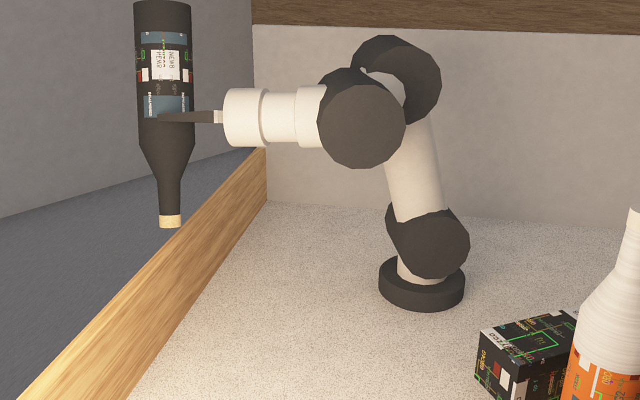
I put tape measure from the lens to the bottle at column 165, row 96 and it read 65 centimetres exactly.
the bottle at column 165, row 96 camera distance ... 65 centimetres
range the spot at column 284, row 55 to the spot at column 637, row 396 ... 73.8 centimetres
